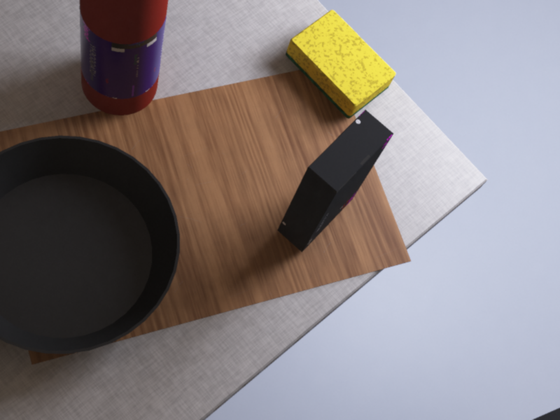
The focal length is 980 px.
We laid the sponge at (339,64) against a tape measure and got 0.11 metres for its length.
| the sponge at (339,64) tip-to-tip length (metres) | 0.11 |
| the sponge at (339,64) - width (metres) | 0.07 |
